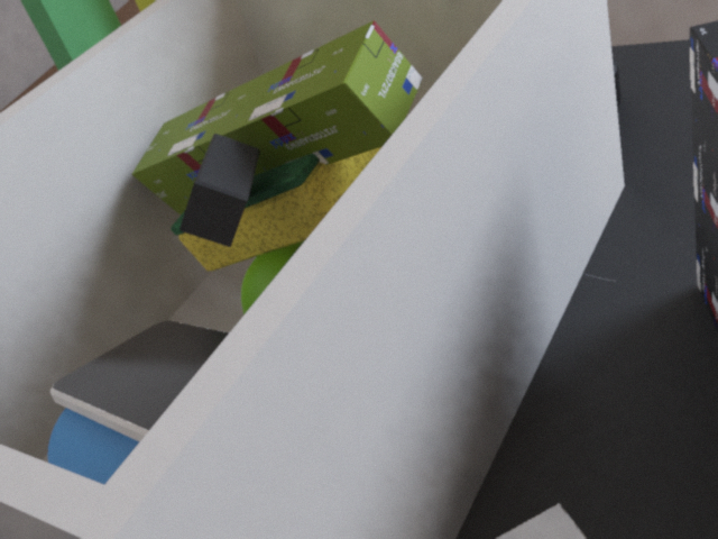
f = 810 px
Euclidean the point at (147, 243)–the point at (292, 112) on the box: 17 centimeters
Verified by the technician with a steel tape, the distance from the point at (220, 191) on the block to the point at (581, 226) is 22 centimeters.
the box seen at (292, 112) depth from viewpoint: 41.5 centimeters
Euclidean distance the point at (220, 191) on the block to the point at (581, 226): 22 centimeters
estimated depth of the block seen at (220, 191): 38.8 centimeters
